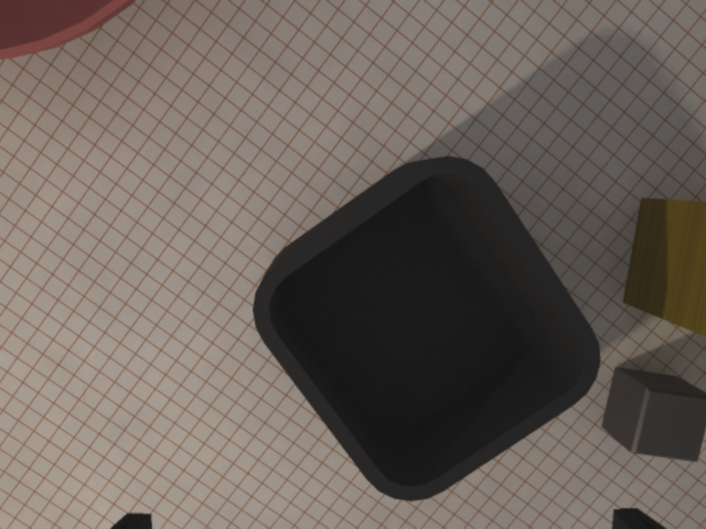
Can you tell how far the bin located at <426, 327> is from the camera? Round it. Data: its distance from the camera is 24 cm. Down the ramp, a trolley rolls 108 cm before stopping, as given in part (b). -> 24 cm
